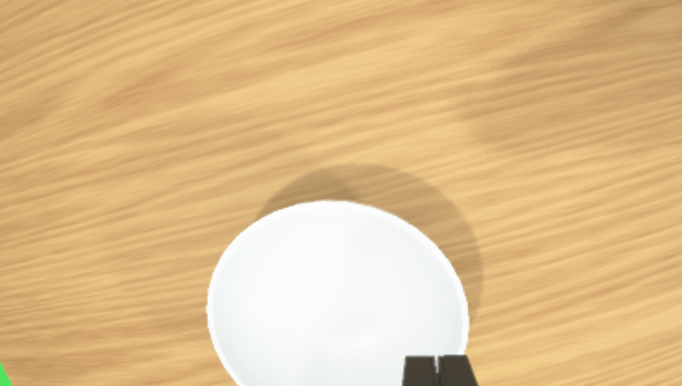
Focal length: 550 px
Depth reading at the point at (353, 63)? Around 26.4 cm
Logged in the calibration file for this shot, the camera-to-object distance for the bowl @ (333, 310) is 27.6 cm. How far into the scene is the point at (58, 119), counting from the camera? Around 26.9 cm
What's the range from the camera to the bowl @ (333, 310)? 27.6 cm
